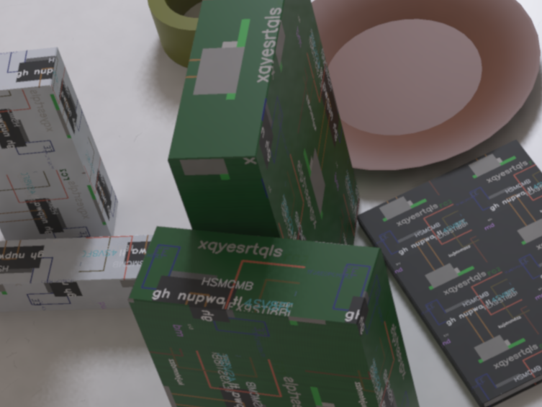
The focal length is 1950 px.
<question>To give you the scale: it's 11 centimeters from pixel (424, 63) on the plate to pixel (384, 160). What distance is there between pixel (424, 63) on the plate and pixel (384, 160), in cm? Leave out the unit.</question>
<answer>11</answer>
